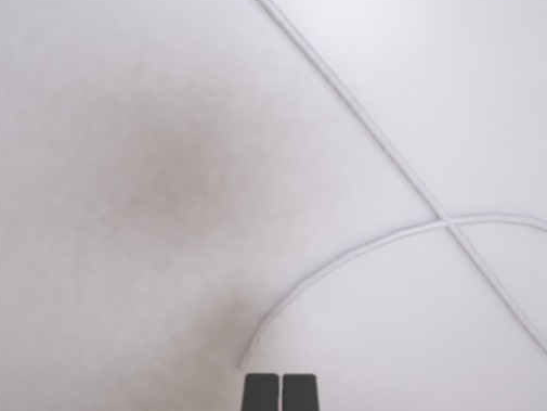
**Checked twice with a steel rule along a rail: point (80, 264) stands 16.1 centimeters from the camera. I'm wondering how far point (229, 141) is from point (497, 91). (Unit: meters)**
0.086

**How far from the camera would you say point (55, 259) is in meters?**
0.161

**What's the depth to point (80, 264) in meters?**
0.161

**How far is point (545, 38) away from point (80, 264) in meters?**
0.169

